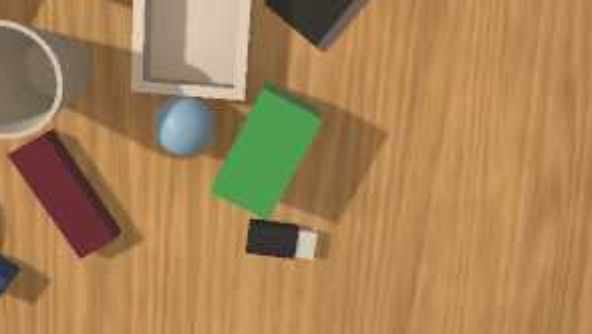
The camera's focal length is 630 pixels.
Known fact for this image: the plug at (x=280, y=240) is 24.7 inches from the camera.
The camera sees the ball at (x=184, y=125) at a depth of 22.1 inches.
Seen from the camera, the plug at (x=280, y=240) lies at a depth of 24.7 inches.
